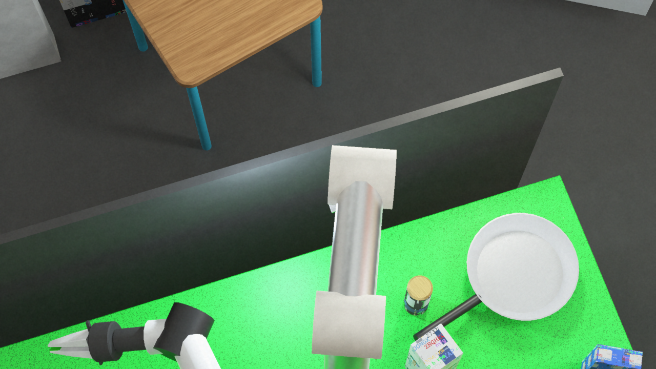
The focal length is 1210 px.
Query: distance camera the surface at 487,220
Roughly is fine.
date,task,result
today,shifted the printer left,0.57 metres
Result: 2.7 metres.
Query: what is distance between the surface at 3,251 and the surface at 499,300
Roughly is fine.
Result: 1 metre.
